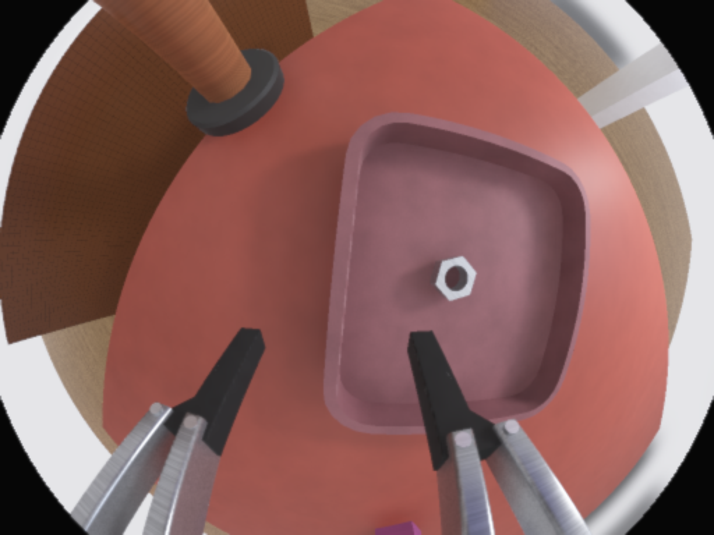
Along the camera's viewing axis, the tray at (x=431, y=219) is 15.2 centimeters out.
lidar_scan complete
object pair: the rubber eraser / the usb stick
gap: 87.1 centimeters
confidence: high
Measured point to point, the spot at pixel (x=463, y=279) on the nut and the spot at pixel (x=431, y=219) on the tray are 4.6 centimeters apart.
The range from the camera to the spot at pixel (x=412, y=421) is 13.6 centimeters.
